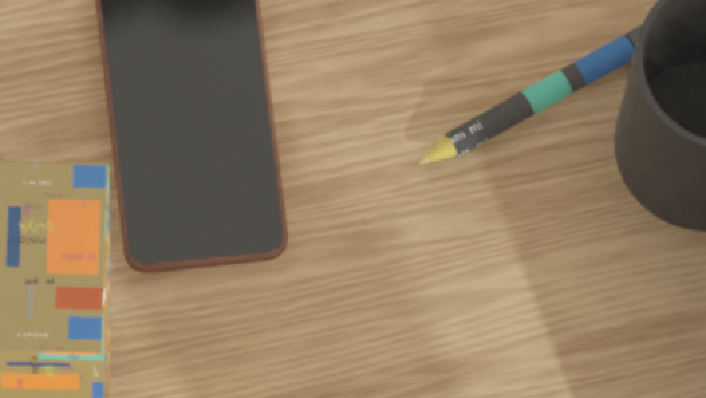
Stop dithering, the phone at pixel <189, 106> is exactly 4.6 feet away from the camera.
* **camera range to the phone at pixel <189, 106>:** 4.6 feet
